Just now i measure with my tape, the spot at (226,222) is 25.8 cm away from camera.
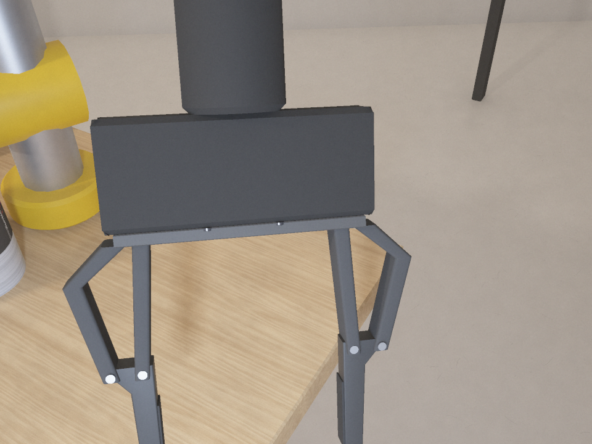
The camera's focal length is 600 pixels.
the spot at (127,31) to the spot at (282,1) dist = 73.2 cm
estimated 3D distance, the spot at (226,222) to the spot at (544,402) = 122.7 cm
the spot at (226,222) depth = 25.8 cm
